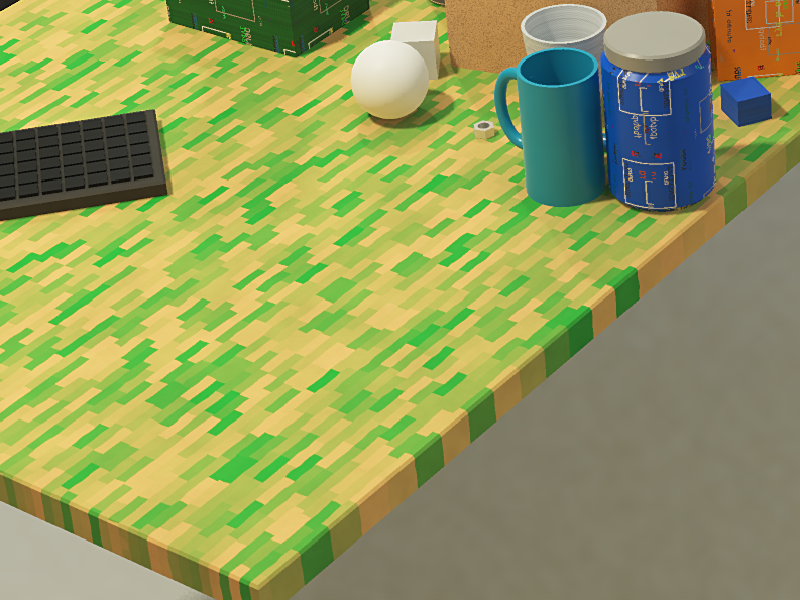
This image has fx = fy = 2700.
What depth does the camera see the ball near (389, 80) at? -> 2.27 m
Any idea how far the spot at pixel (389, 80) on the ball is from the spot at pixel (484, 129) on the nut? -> 0.09 m
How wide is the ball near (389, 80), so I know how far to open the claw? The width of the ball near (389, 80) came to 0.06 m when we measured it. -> 0.06 m
